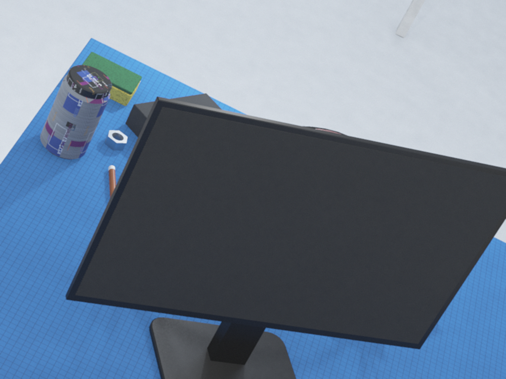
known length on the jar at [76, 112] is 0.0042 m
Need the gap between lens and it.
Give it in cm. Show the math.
0.0042 m can't be right, so I'll go by the picture.
Real span ≈ 15.3 cm
Opposite edges: (57, 156), (95, 68)
Apparent span = √((95 − 57)² + (156 − 68)²) = 96 px
Focal length ≈ 1510 px
Distance from the camera = focal length × real span / apparent span = 1510 × 15.3 / 96 = 240.7 cm
